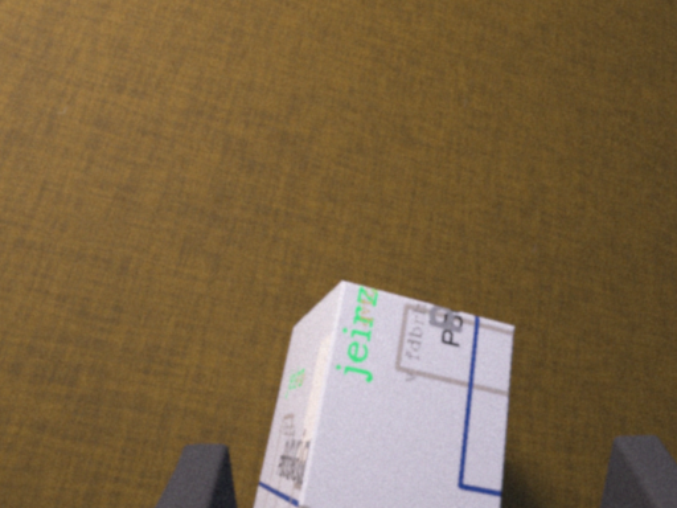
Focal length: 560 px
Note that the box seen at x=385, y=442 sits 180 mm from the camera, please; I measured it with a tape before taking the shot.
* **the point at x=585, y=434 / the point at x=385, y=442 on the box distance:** 173 mm
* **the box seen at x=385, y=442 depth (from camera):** 180 mm
